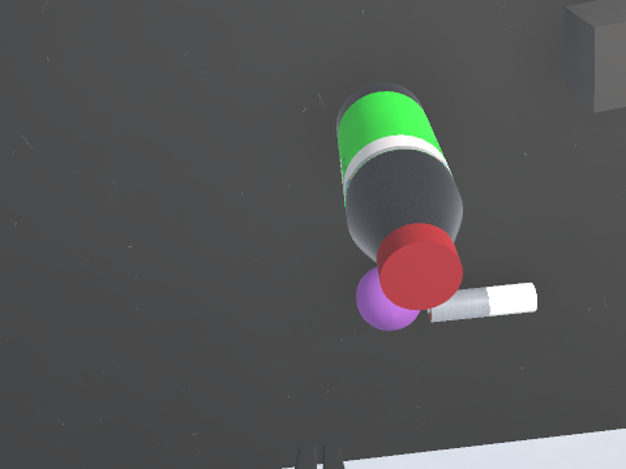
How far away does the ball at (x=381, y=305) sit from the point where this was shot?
Around 38.4 centimetres.

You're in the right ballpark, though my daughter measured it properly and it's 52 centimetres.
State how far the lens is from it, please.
52 centimetres.

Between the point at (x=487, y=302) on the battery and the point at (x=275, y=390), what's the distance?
Around 21.5 centimetres.

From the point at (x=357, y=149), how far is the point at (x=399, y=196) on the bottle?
Around 6.6 centimetres.

